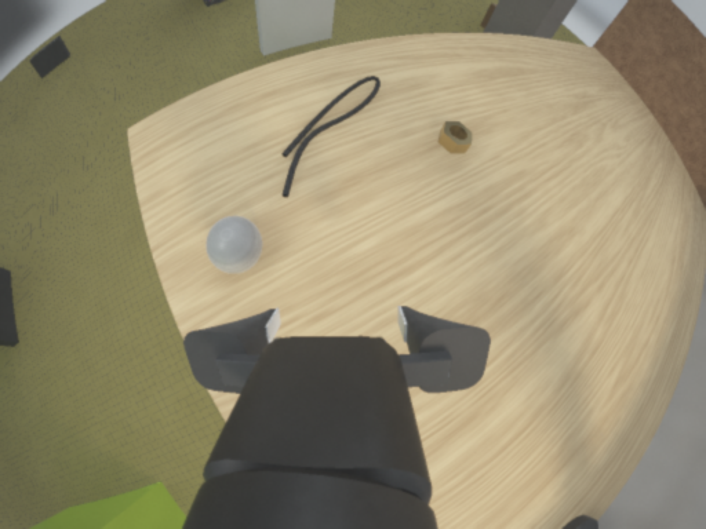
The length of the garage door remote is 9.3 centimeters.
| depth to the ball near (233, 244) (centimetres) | 18 |
